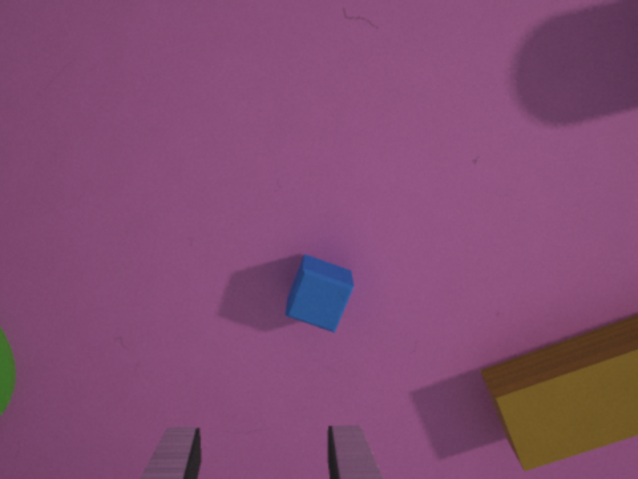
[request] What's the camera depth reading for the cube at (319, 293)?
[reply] approx. 20.4 cm
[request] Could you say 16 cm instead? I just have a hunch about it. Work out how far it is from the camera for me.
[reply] approx. 20.4 cm
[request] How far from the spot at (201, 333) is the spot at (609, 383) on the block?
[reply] approx. 17.2 cm
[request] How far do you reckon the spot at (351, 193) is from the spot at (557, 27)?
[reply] approx. 9.8 cm
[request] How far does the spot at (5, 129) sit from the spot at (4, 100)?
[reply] approx. 1.2 cm
